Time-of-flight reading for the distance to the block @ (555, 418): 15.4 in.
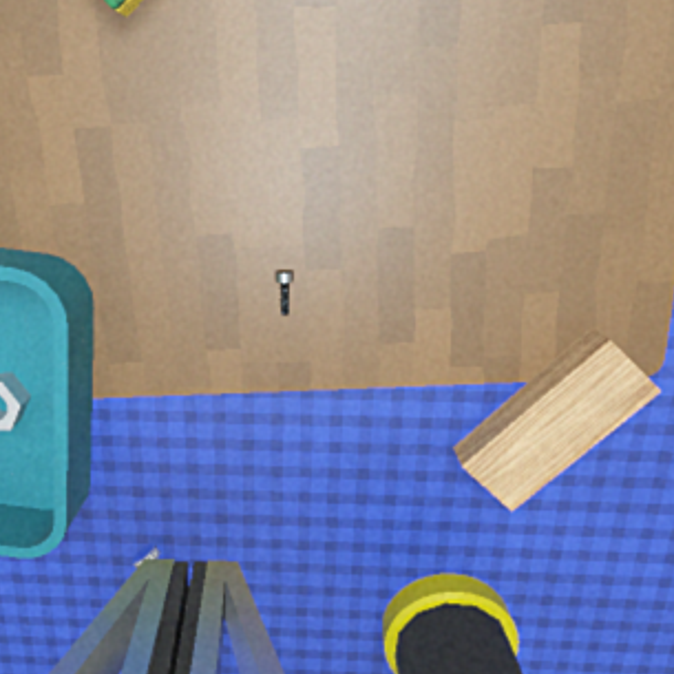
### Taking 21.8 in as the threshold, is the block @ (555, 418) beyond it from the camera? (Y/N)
N

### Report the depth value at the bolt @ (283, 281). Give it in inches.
14.7

